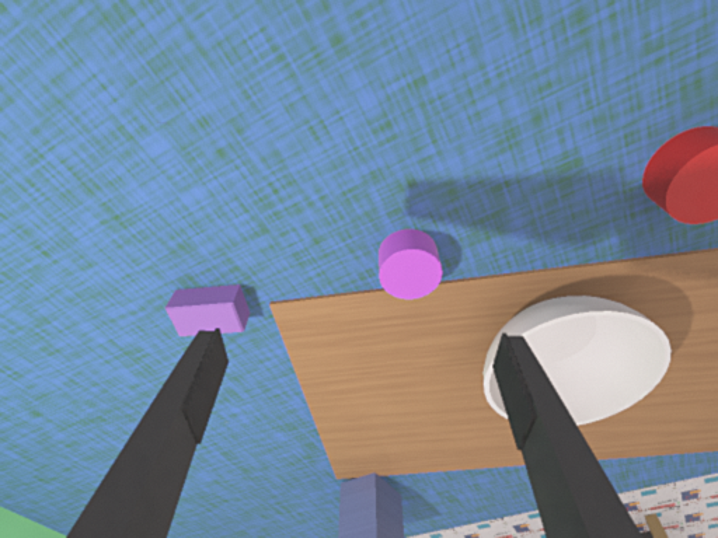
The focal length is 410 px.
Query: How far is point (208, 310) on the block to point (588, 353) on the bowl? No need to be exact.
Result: 10 inches.
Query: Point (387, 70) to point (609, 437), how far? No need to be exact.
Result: 14 inches.
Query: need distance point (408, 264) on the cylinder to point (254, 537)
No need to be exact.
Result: 17 inches.
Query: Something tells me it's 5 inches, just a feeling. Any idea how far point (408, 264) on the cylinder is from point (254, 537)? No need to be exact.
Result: 17 inches.
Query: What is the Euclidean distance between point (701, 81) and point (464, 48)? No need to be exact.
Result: 4 inches.
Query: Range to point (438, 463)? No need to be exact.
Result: 15 inches.
